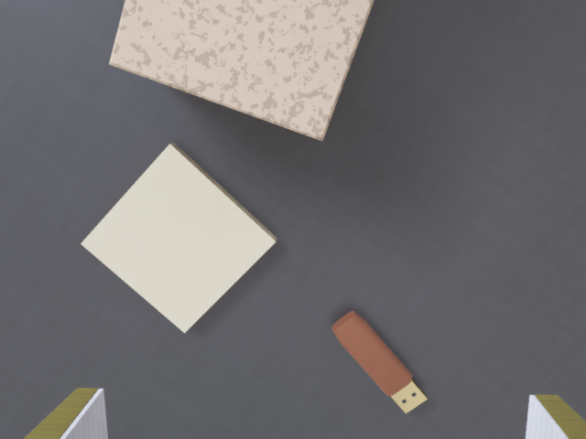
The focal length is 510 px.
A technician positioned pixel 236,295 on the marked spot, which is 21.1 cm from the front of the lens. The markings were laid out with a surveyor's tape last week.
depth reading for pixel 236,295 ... 21.1 cm.
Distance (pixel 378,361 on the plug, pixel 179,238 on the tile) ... 9.5 cm.
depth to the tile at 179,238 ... 20 cm.
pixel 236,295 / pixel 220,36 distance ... 10.8 cm.
